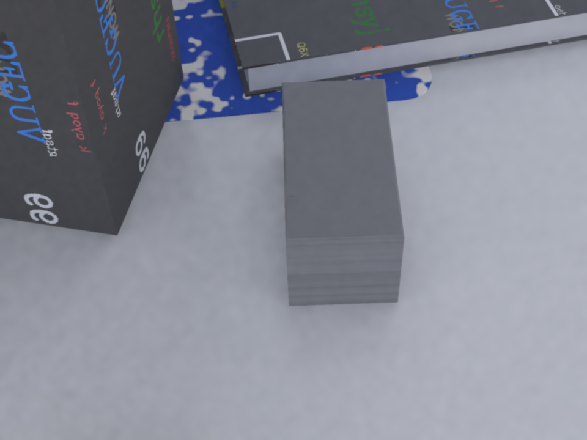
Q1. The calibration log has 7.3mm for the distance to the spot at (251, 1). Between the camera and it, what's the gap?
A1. 7.3mm can't be right. It looks like about 350mm.

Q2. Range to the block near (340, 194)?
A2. Around 265mm.

